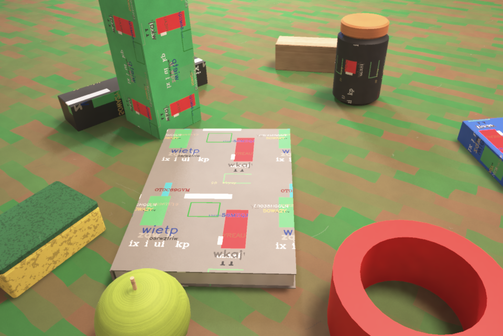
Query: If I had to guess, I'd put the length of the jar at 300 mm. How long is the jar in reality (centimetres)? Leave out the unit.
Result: 11.5
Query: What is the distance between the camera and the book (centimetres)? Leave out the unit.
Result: 36.8
